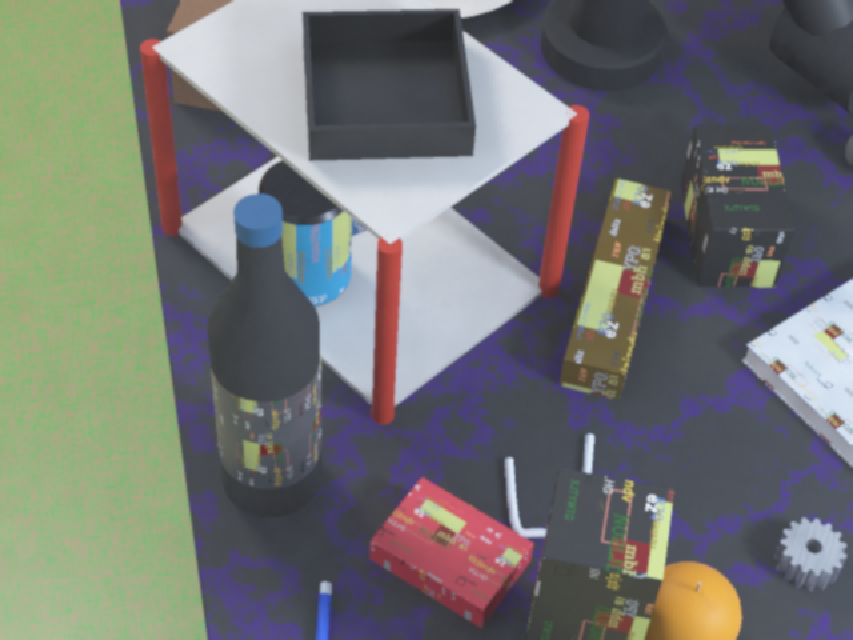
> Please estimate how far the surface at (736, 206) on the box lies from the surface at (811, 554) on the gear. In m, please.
0.3 m.
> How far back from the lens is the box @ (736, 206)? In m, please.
1.35 m.
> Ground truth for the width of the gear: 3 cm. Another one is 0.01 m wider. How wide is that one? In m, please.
0.04 m.
